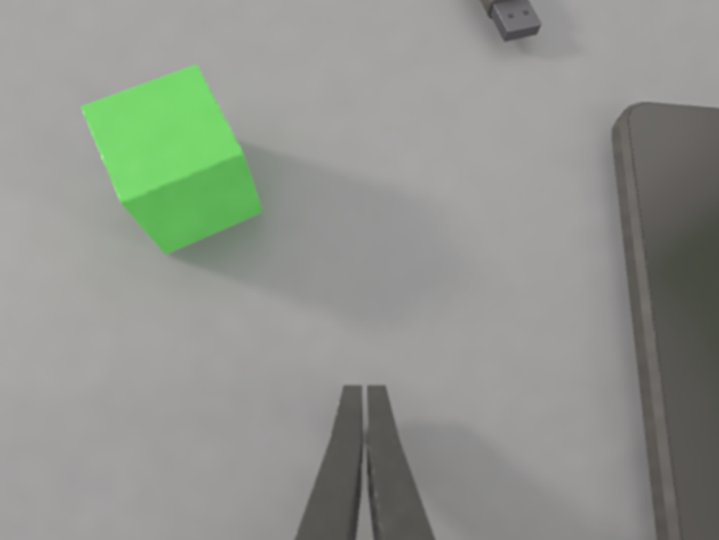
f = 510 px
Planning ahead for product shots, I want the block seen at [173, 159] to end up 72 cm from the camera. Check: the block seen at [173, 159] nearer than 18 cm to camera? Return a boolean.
true

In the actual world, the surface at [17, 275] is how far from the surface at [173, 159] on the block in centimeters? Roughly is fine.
6

